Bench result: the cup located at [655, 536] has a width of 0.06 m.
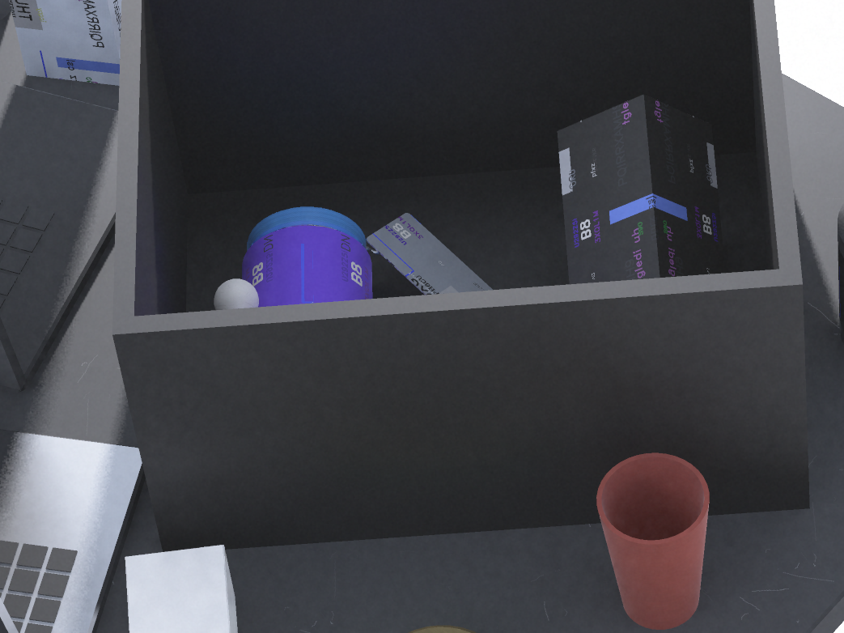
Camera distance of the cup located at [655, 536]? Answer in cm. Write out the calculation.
True size = 6.0 cm, as given
Opposite edges: (609, 553), (705, 528)
Size in the image = sqrt((705 - 609)**2 + (553 - 528)**2) = 99 px
Focal length ~ 4350 px
Depth = focal length * true size / size in the image = 4350 * 6.0 / 99 = 263.6 cm
